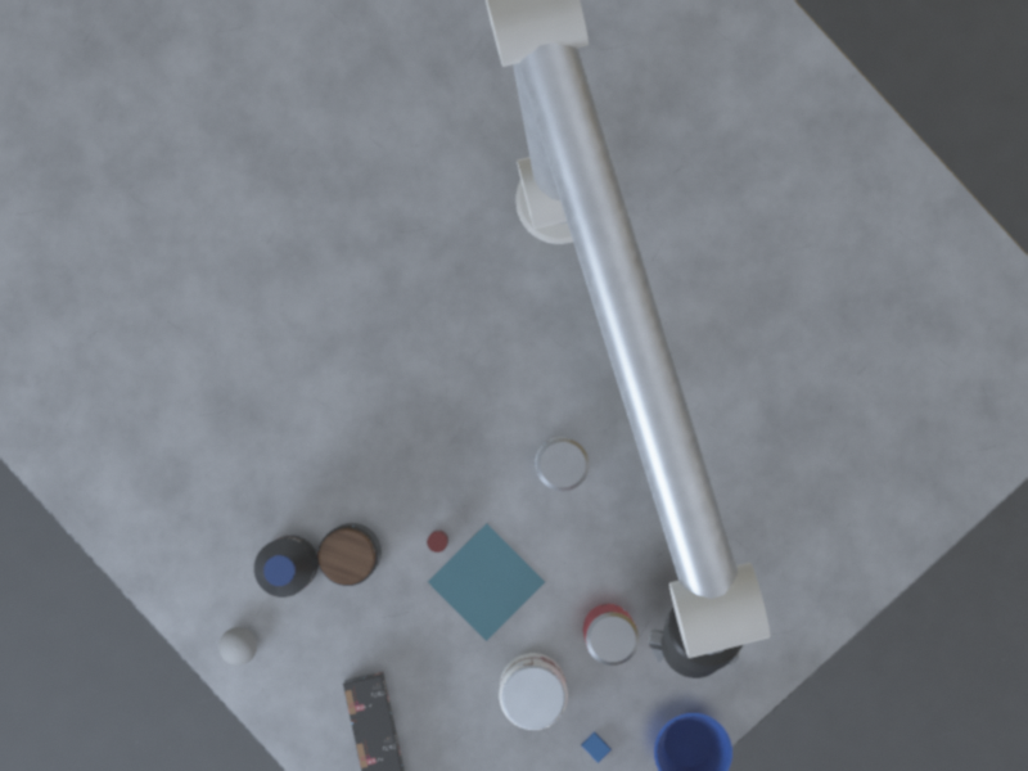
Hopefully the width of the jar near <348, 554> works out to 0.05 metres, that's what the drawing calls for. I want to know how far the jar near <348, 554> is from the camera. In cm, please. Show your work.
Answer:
Real size ≈ 6.5 cm
Endpoints: (326, 576), (371, 531)
Size in the image = √((371 − 326)² + (576 − 531)²) = 64 px
Focal length ≈ 2730 px
Distance from the camera = focal length × real size ÷ size in the image = 2730 × 6.5 ÷ 64 = 277.3 cm
